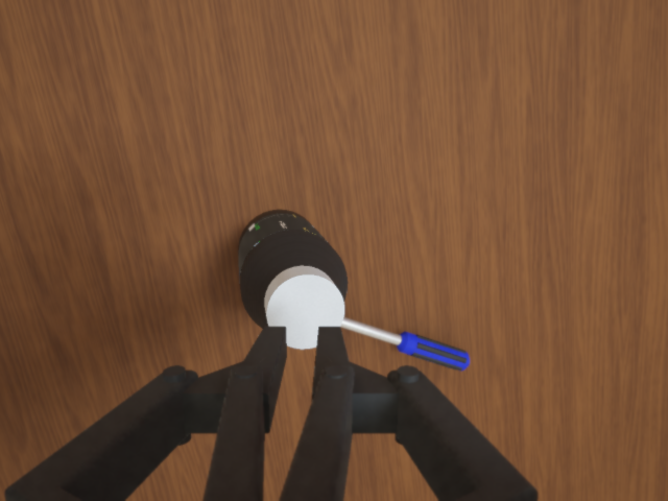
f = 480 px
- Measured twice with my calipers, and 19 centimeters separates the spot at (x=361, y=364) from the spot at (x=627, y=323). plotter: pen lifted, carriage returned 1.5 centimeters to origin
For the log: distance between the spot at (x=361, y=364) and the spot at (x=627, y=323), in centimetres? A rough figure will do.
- The stated value is 19 centimeters.
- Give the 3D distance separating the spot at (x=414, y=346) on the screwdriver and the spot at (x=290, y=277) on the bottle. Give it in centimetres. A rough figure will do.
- I get 14 centimeters.
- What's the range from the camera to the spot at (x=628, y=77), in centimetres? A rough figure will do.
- That's 28 centimeters.
